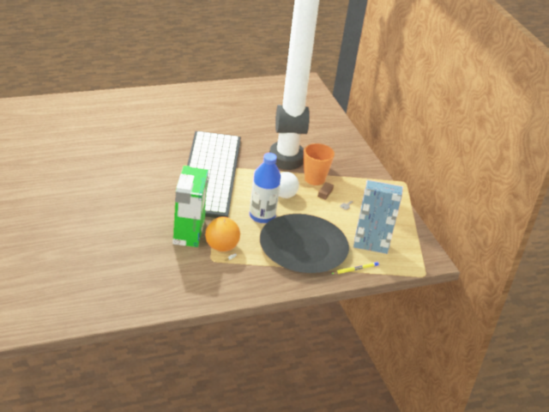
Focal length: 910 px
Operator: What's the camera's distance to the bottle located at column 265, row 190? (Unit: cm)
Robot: 221cm
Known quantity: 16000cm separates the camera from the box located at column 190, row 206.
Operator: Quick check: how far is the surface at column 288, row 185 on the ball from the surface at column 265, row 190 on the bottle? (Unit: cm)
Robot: 13cm
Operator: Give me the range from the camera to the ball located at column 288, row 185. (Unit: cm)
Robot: 232cm
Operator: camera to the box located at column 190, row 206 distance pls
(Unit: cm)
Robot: 16000cm can't be right. It looks like about 210cm.
